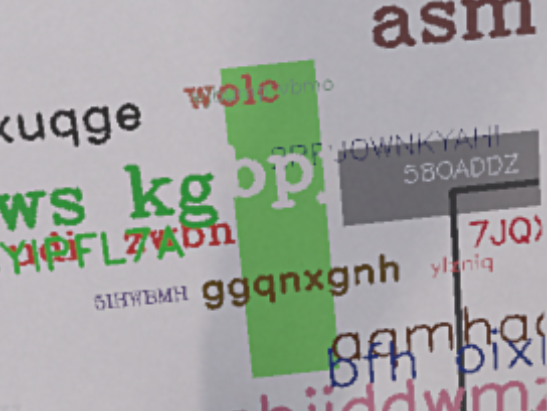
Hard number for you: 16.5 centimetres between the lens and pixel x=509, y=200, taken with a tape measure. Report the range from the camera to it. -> 16.5 centimetres.
